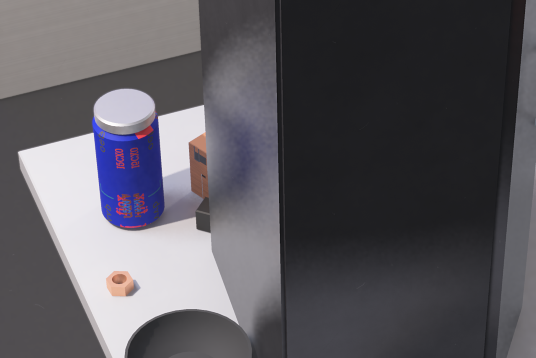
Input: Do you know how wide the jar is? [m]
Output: roughly 0.07 meters
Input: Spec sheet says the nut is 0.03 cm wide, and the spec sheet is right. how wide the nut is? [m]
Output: It looks closer to 0.03 meters, so I'd double-check that 0.03 cm.
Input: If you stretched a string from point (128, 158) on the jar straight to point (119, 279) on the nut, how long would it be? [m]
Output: roughly 0.13 meters
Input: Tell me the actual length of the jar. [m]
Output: roughly 0.16 meters
